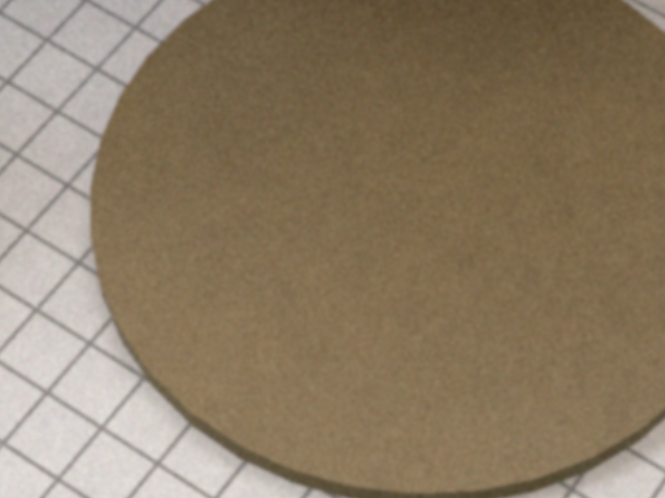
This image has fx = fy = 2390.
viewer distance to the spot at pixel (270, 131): 35.8 centimeters.
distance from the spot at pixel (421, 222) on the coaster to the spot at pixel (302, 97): 2.9 centimeters.
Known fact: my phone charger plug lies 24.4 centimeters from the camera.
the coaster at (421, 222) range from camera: 35 centimeters.
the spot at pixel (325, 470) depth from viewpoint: 32.8 centimeters.
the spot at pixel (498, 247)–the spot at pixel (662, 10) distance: 5.4 centimeters.
